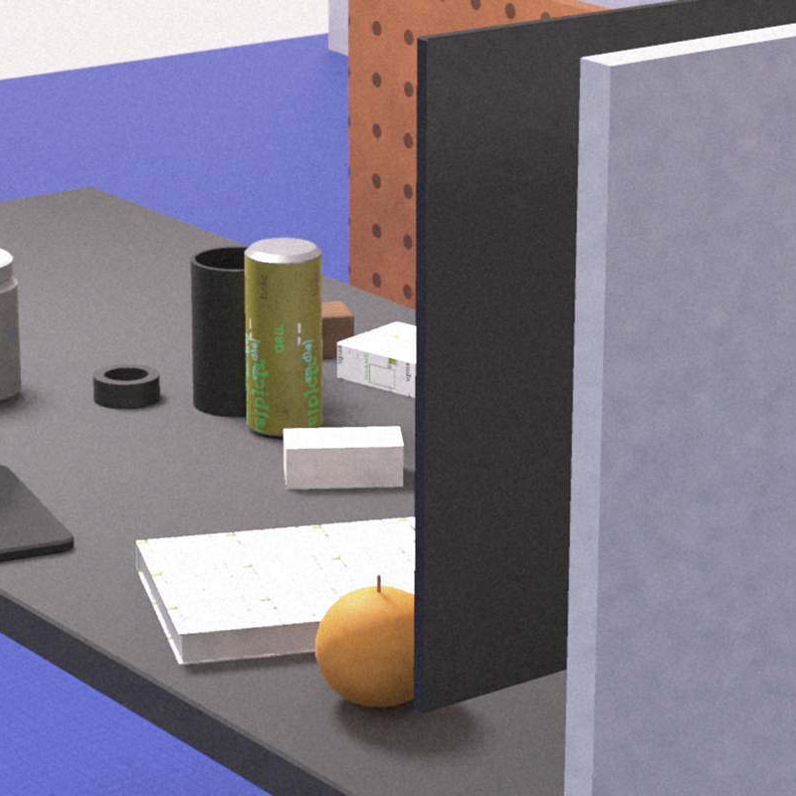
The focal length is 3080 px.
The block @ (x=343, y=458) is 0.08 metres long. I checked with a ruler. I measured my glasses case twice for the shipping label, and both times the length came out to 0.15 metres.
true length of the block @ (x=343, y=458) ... 0.08 metres
